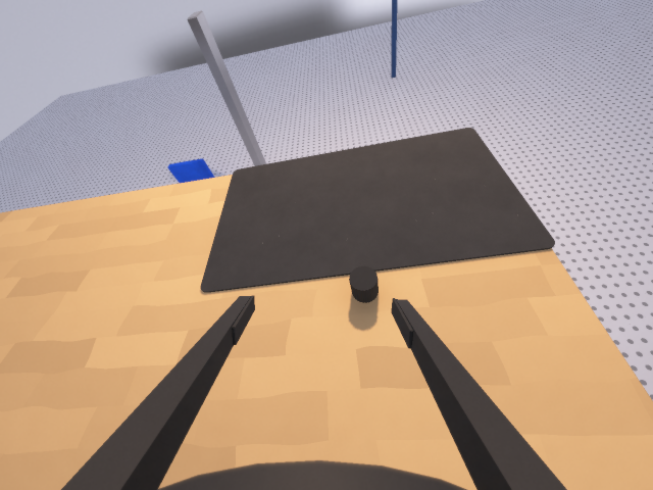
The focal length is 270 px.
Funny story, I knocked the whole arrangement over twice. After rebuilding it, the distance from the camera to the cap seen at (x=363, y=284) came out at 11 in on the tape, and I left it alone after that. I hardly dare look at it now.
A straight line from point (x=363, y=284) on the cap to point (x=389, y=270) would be 2 in long.
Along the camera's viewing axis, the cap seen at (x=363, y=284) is 11 in out.
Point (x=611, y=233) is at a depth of 52 in.
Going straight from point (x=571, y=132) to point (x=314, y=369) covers 95 in.
